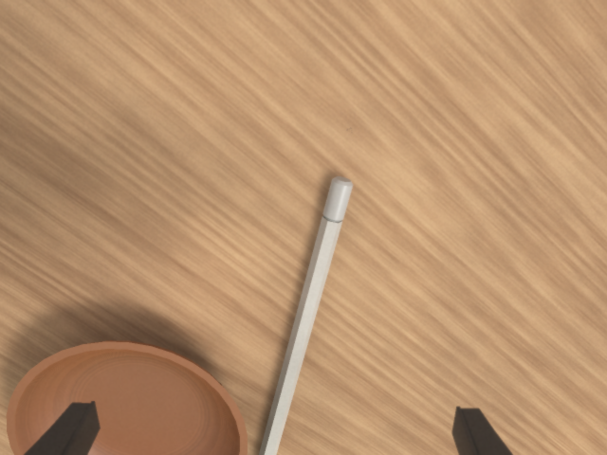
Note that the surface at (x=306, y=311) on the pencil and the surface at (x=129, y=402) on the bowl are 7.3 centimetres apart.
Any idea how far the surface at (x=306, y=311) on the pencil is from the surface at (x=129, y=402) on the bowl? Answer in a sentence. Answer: Between the surface at (x=306, y=311) on the pencil and the surface at (x=129, y=402) on the bowl, the distance is 7.3 centimetres.
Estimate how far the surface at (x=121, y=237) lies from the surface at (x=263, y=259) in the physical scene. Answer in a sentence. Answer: The direct distance between the surface at (x=263, y=259) and the surface at (x=121, y=237) works out to 4.4 centimetres.
